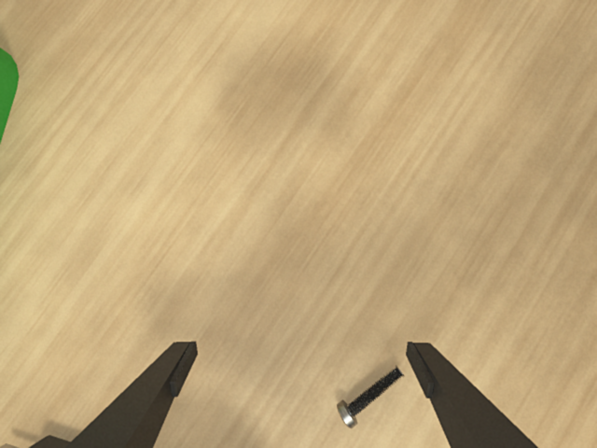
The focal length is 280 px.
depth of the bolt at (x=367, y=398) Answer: 131 mm.
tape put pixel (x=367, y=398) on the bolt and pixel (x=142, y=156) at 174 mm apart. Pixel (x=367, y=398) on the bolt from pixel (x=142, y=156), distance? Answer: 174 mm.
